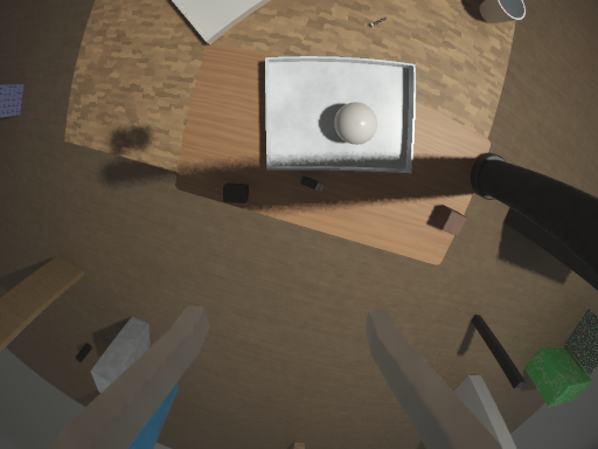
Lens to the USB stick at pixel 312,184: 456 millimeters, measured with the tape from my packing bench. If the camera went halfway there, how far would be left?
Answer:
228 millimeters.
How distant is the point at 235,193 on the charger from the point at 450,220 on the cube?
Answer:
About 381 millimeters.
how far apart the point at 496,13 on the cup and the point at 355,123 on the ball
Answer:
About 358 millimeters.
